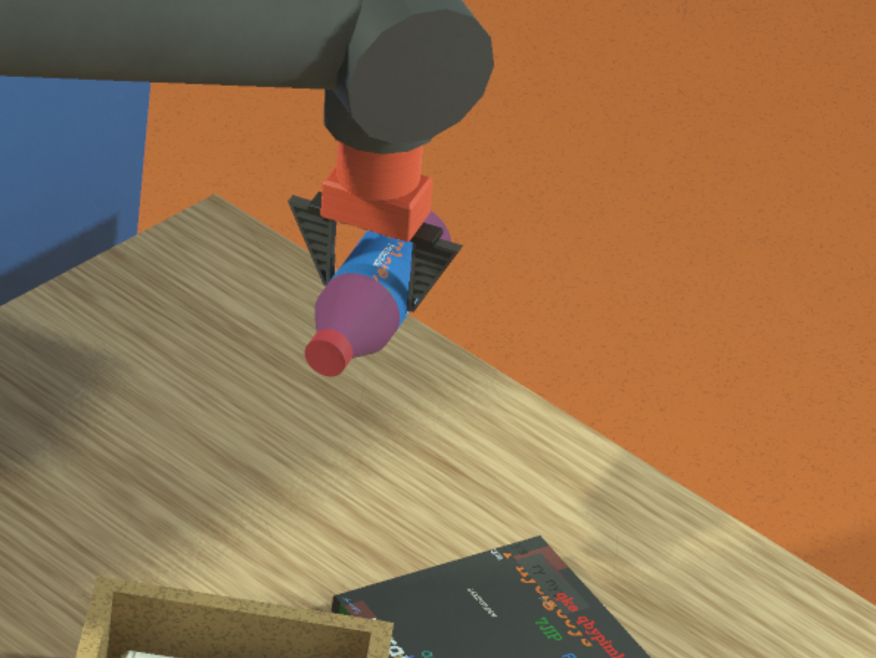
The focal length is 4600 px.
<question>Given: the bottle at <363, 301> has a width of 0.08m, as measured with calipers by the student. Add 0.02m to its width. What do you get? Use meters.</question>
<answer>That would be 0.1m.</answer>
